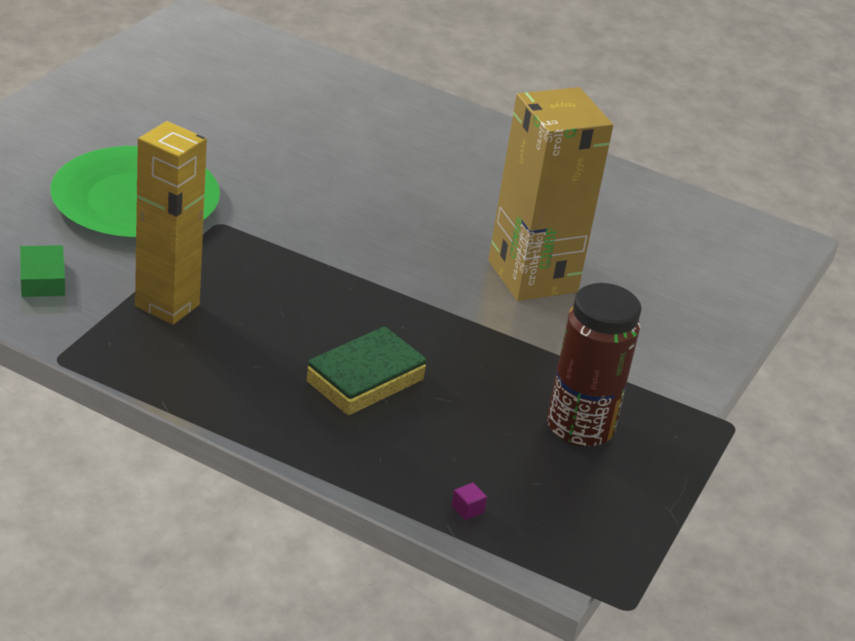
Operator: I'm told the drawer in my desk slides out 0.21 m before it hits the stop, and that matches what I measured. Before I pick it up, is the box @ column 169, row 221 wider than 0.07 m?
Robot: No.
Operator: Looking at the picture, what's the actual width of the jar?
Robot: 0.06 m, roughly.
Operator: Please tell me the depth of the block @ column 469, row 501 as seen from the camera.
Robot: Estimated at 1.35 m.
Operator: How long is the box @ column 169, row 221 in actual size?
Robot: Roughly 0.19 m.
